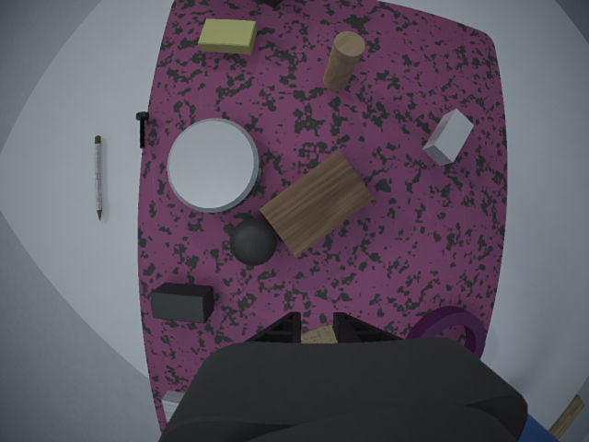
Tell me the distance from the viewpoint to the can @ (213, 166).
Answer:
23.6 centimetres or so.
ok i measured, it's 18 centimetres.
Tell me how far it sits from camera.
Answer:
The depth is 18 centimetres.
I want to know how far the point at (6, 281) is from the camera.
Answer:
84.4 centimetres from the camera.
